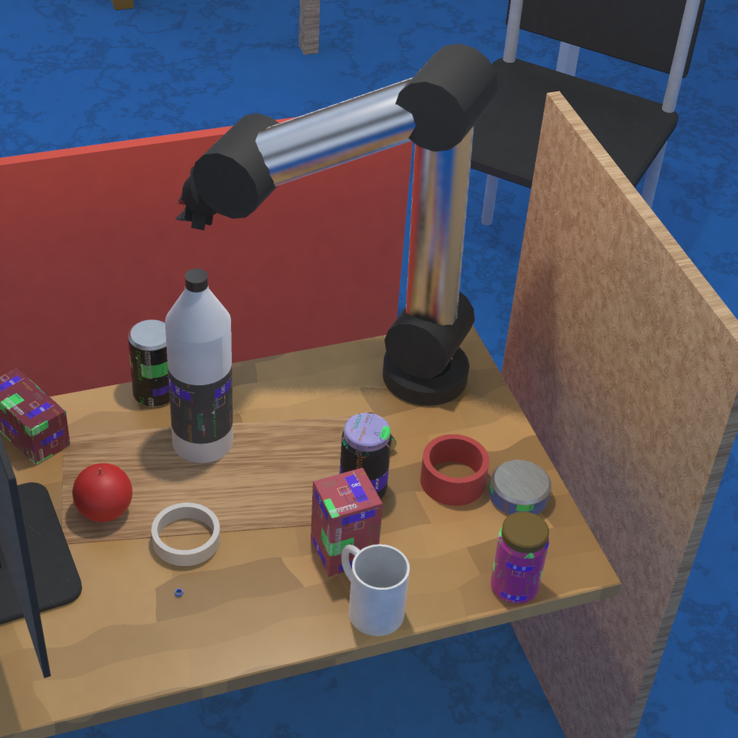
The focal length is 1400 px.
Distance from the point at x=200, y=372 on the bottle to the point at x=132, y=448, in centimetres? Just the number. 21
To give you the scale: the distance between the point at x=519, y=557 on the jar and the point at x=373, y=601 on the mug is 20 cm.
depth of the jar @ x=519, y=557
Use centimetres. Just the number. 181
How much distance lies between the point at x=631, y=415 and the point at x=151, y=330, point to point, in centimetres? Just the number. 71
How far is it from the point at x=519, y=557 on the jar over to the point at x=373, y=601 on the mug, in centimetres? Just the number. 20
